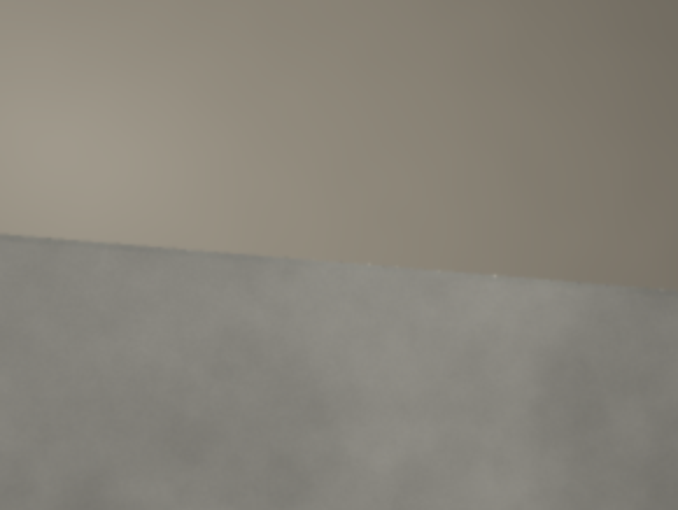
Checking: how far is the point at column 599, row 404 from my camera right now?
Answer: Roughly 0.155m.
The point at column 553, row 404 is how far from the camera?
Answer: Roughly 0.157m.
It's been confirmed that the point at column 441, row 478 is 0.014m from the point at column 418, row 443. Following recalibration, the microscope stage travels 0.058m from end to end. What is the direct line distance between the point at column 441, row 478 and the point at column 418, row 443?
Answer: 0.014m.
